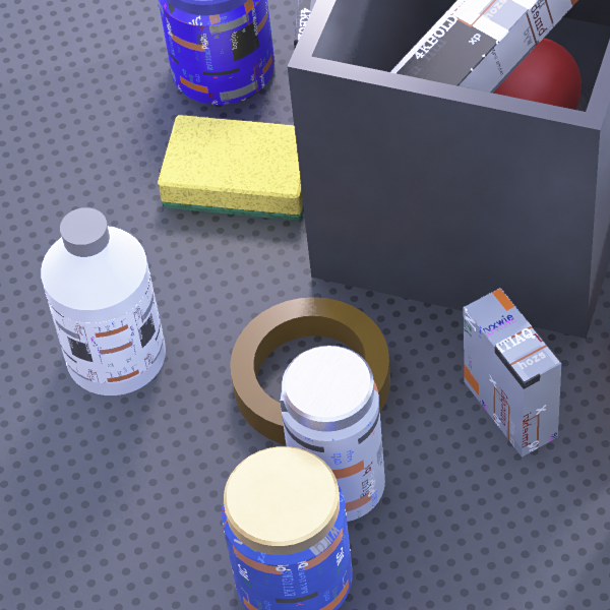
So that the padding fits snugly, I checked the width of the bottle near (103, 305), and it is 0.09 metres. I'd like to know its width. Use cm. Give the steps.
Real size ≈ 9.0 cm (as stated)
No estimate is needed, so the answer is 9.0 cm.
